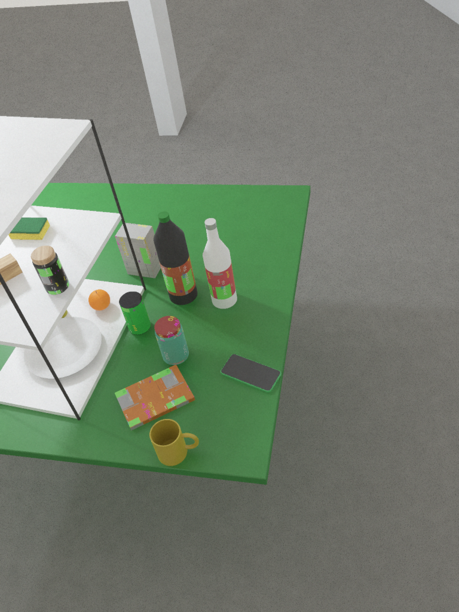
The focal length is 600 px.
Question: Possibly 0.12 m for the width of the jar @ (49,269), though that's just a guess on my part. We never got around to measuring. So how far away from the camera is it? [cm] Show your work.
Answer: True size ≈ 5.9 cm
Edge pixels: (38, 275), (61, 264)
Size in pixels = √((61 - 38)² + (275 - 264)²) = 25 px
Distance from the camera = focal length × true size / size in pixels = 600 × 5.9 / 25 = 141.6 cm
